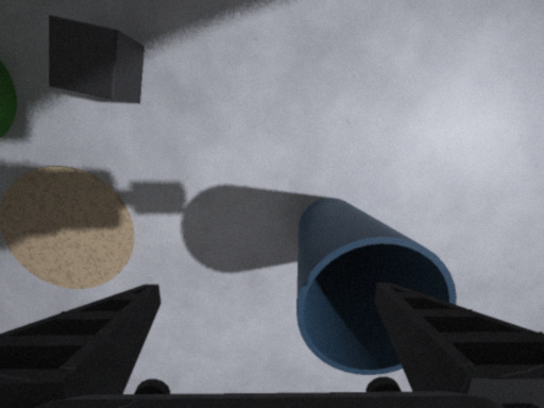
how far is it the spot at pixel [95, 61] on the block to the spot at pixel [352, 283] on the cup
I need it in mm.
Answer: 205 mm
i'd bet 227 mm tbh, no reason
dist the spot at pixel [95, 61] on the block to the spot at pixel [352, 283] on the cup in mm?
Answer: 205 mm
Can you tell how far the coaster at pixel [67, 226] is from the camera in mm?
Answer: 223 mm
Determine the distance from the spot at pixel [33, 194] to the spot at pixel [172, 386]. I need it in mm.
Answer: 203 mm
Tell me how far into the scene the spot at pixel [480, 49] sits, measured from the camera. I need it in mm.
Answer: 195 mm
